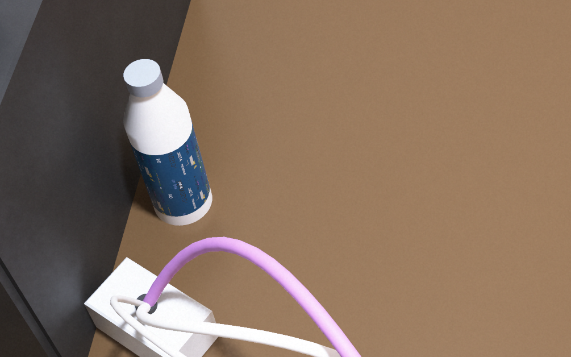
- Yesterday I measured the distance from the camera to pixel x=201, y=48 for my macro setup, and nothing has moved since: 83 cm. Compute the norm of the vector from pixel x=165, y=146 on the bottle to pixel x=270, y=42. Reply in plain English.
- Pixel x=165, y=146 on the bottle and pixel x=270, y=42 are 20.2 cm apart.
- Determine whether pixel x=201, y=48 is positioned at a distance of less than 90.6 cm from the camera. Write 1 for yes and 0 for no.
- 1
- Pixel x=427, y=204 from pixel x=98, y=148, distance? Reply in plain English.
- The 3D distance between pixel x=427, y=204 and pixel x=98, y=148 comes to 23.1 cm.
